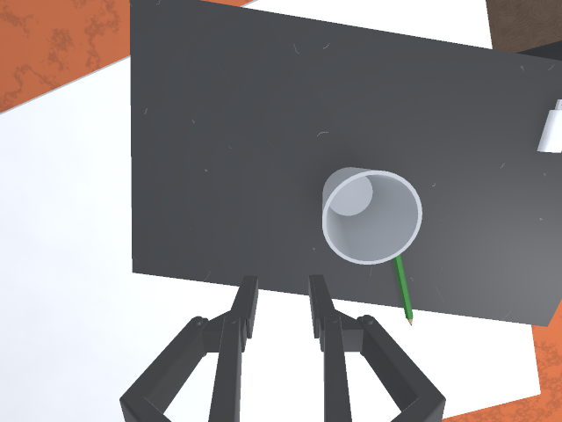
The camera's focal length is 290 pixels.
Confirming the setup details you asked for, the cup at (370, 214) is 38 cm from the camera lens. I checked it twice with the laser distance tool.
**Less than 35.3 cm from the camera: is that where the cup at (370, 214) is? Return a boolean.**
False

